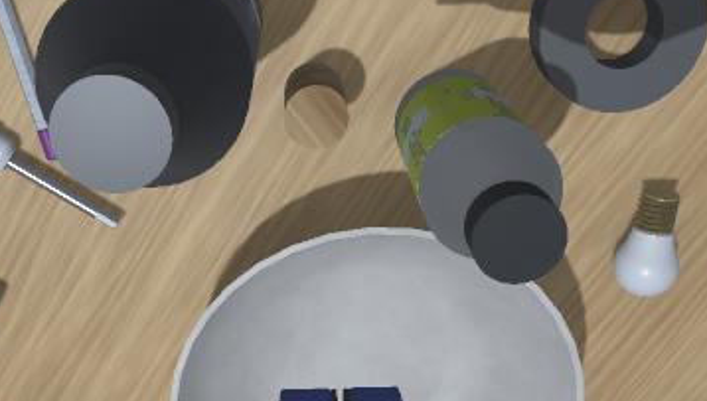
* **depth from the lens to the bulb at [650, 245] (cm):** 40
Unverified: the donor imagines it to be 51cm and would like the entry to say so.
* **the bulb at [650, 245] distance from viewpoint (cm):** 40
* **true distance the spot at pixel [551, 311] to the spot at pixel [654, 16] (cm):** 13
